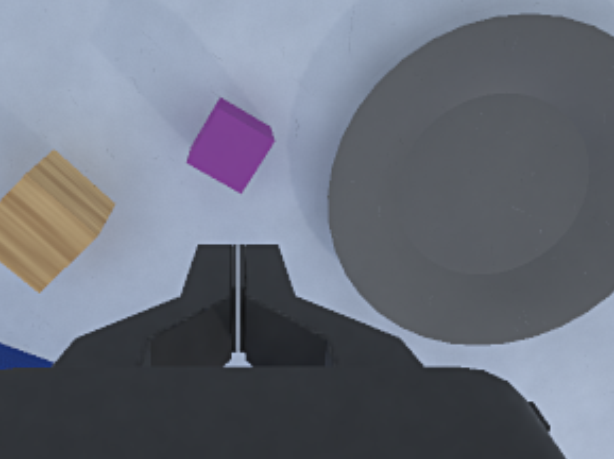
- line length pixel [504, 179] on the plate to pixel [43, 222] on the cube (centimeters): 24
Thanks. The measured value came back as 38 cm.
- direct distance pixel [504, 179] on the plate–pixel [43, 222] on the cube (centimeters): 38
